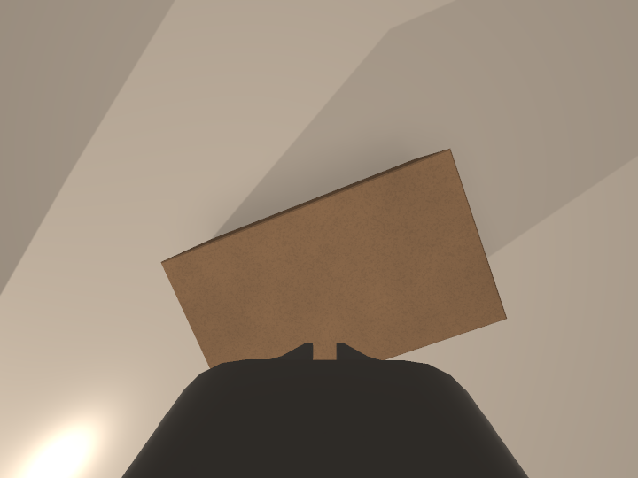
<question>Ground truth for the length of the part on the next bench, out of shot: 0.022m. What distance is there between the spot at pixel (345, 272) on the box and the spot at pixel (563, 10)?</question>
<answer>0.225m</answer>
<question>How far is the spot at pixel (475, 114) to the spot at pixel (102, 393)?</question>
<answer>0.356m</answer>
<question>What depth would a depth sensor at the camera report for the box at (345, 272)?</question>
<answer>0.184m</answer>
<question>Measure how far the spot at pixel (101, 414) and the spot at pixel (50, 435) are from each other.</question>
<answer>0.05m</answer>
